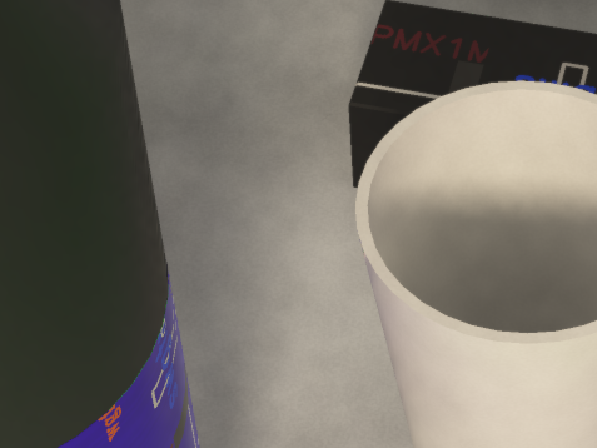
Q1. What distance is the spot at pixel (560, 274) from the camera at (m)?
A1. 0.562 meters

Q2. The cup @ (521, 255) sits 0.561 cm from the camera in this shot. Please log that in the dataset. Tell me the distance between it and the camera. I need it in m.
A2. Roughly 0.561 meters. The 0.561 cm figure must have the wrong number or unit.

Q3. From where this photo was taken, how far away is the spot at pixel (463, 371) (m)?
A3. 0.49 meters

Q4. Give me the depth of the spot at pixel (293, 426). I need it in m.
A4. 0.581 meters

